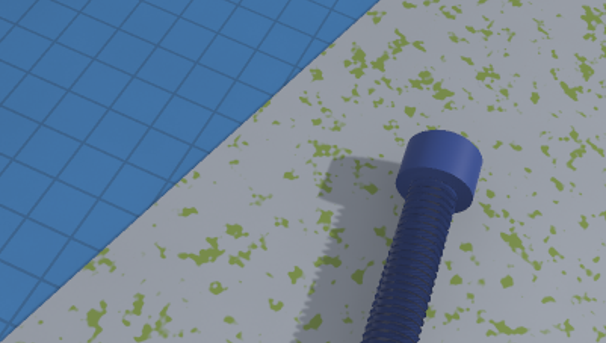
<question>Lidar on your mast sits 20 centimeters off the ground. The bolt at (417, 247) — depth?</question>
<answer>22.2 centimeters</answer>
